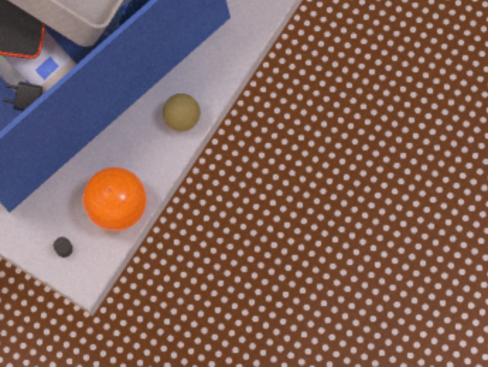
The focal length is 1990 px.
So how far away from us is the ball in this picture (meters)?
The depth is 2.61 m.
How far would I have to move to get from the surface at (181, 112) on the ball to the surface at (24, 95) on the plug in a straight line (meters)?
Straight line: 0.21 m.
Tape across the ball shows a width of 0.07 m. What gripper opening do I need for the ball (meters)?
0.07 m wide.
